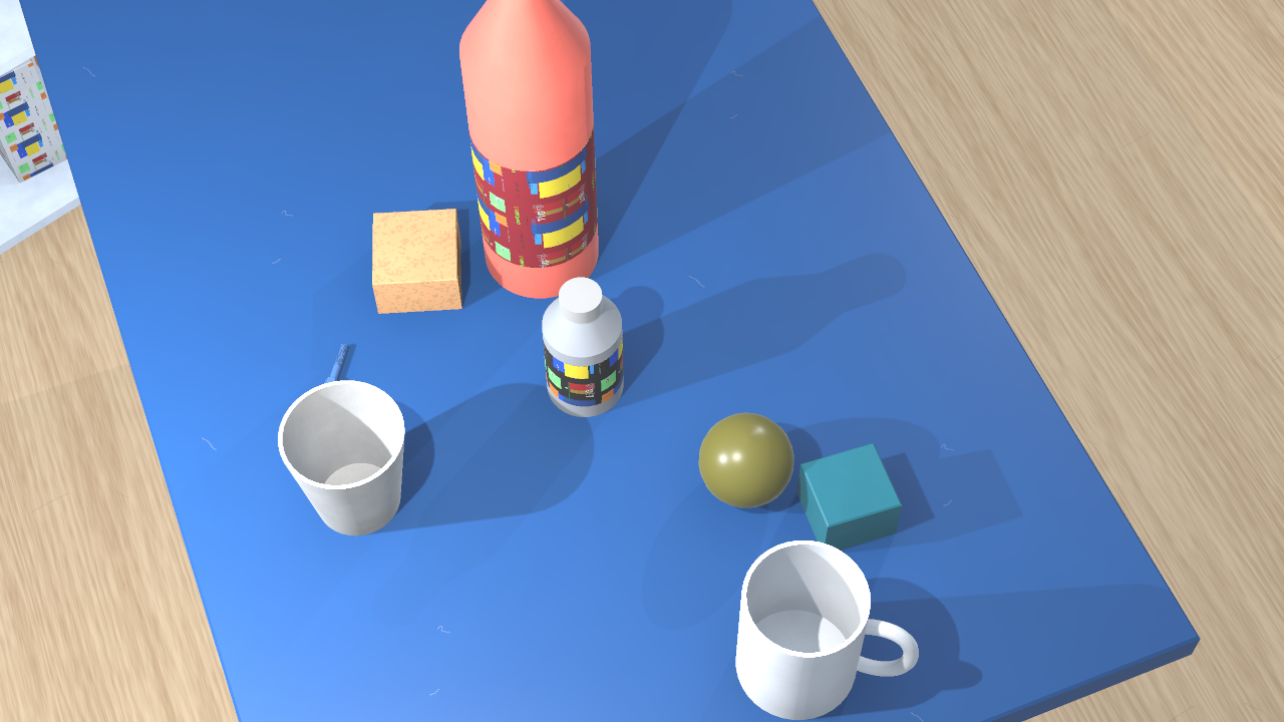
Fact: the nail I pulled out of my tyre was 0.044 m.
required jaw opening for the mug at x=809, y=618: 0.1 m
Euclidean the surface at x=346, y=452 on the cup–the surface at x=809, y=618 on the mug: 0.35 m
